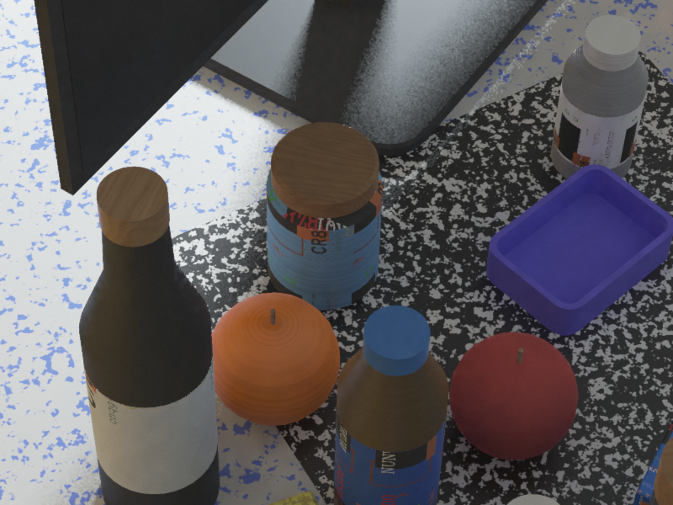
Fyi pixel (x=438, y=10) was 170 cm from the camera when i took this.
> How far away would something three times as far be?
That comes to 510 cm.
